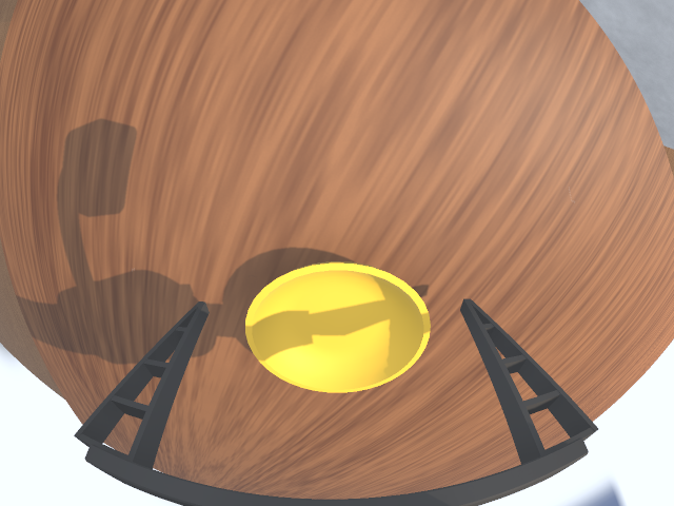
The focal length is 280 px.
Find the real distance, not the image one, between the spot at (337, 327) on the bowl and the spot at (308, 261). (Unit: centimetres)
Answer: 3.7 centimeters
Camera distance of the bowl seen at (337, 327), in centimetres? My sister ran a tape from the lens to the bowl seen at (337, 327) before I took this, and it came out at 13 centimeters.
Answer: 13 centimeters
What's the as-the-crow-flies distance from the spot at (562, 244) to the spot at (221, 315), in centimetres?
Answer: 18.4 centimeters
